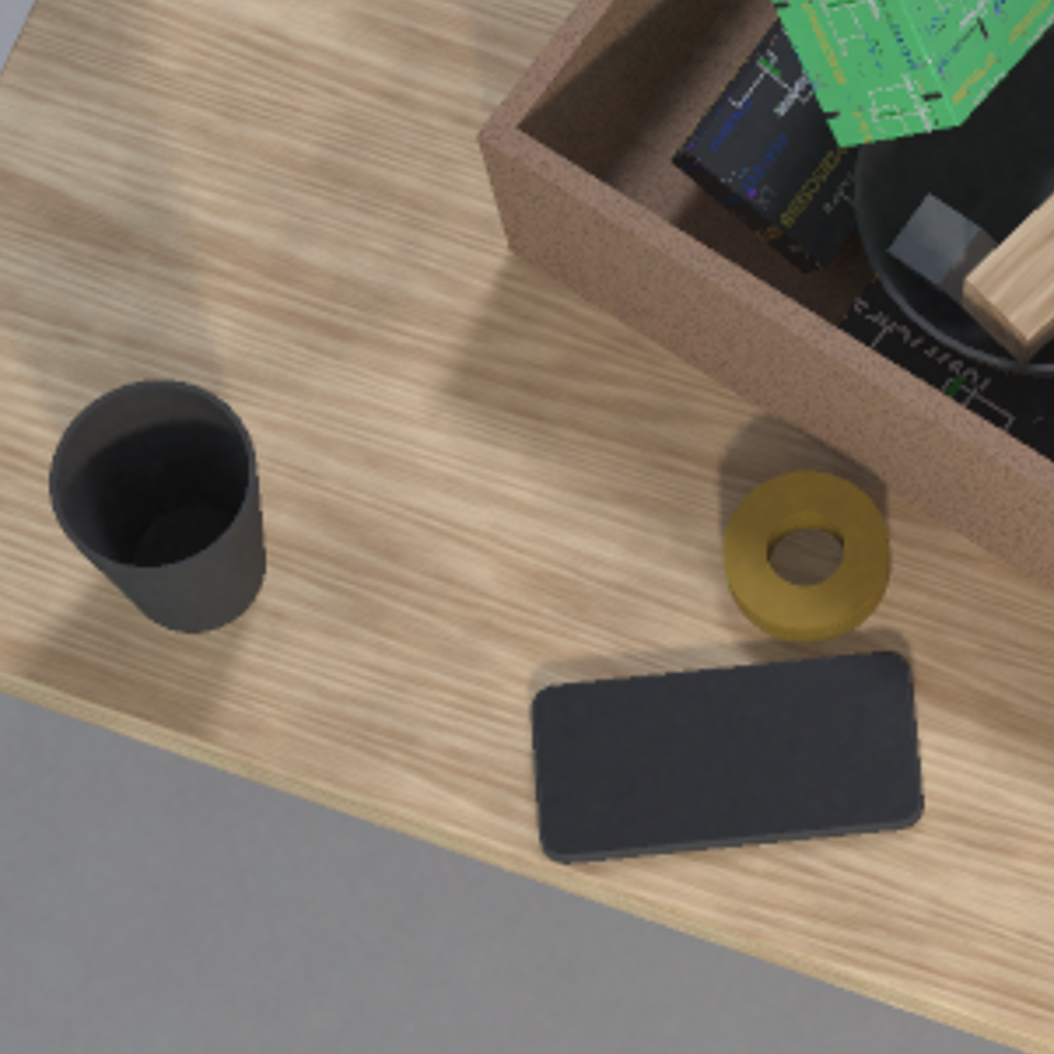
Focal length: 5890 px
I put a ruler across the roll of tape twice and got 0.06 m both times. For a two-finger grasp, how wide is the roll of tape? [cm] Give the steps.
Real size ≈ 6.0 cm (from the question)
No estimate is needed, so the answer is 6.0 cm.
